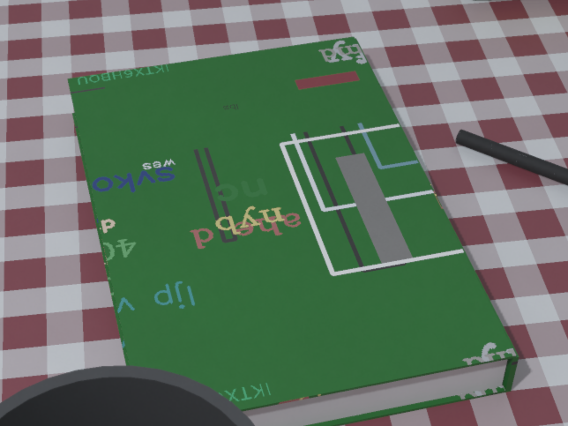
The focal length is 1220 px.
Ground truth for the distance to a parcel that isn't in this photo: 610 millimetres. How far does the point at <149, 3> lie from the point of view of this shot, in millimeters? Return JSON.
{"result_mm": 539}
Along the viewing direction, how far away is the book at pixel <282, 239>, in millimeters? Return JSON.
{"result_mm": 409}
